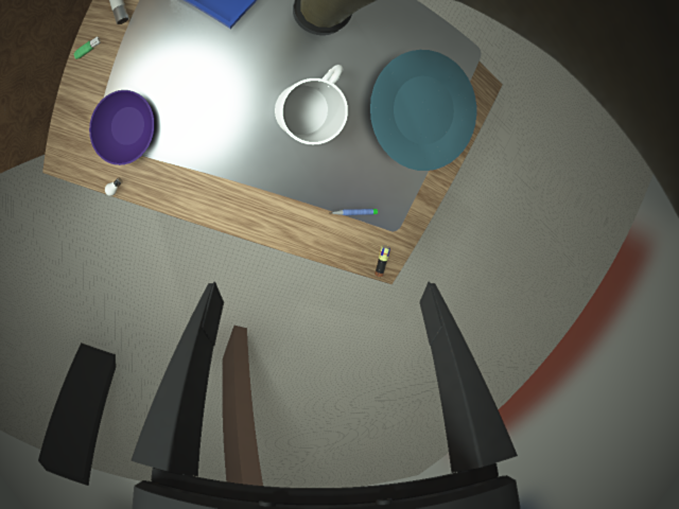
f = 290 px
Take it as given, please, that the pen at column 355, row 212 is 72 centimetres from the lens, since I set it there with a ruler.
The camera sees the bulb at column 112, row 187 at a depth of 50.7 centimetres.
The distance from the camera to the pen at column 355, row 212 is 72 centimetres.
